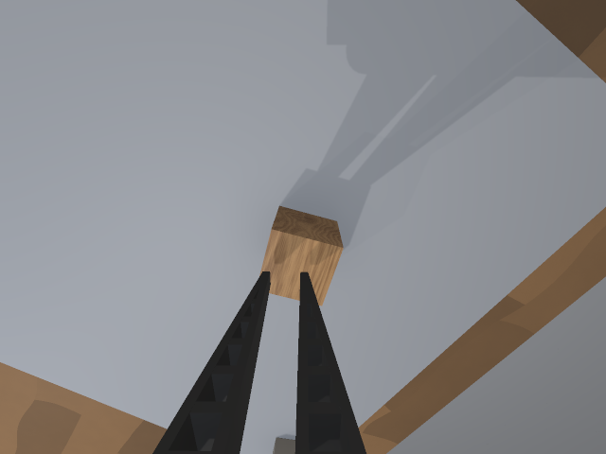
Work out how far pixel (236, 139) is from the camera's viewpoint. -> 17.5 cm
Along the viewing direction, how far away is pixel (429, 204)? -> 18.8 cm
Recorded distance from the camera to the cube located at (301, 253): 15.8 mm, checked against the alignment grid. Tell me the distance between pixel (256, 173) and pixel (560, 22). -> 18.5 cm
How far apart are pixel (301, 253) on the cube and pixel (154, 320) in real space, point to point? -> 15.5 cm
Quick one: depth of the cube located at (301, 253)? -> I think there's been a mix-up: it looks like 15.8 cm, not 15.8 mm.
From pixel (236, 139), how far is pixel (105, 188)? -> 9.7 cm
